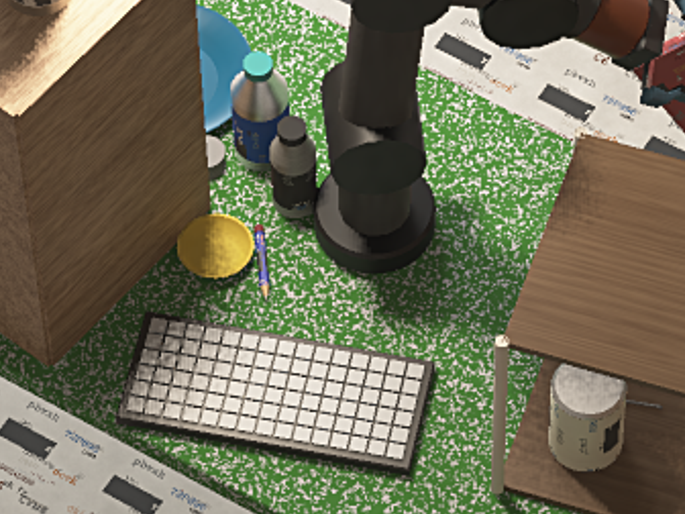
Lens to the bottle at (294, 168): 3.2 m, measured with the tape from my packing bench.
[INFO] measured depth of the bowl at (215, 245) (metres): 3.2
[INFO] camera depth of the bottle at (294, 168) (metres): 3.2
